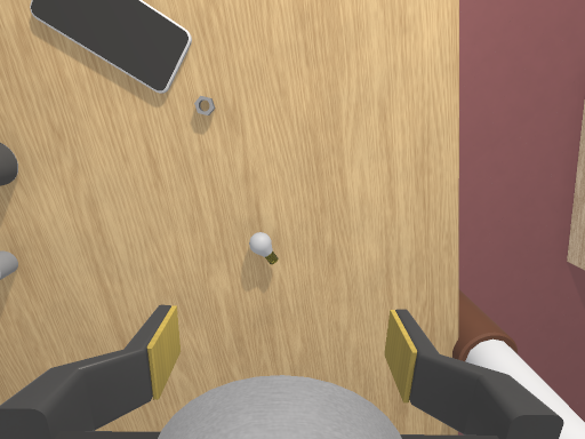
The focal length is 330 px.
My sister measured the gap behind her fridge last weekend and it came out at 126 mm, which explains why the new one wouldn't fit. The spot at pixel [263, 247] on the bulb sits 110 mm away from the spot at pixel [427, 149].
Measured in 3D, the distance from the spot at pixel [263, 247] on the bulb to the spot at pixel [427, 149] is 110 mm.
